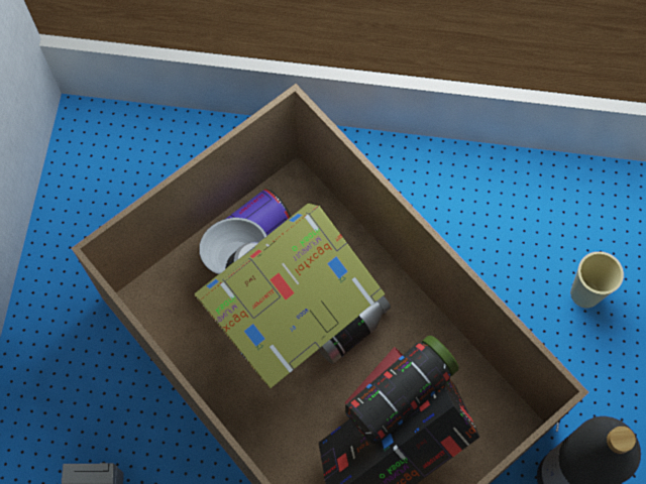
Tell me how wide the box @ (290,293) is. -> Around 0.7 feet
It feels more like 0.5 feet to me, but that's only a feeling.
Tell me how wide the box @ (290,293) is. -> Around 0.7 feet
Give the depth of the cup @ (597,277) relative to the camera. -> Around 5.4 feet
